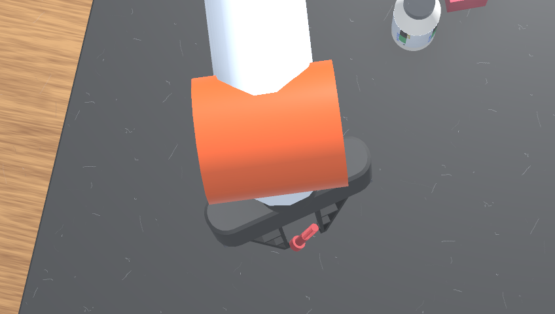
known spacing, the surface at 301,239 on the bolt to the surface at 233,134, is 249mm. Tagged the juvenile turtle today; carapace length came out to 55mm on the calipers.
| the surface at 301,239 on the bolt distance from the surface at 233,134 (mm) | 249 |
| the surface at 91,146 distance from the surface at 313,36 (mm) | 185 |
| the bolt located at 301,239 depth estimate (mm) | 828 |
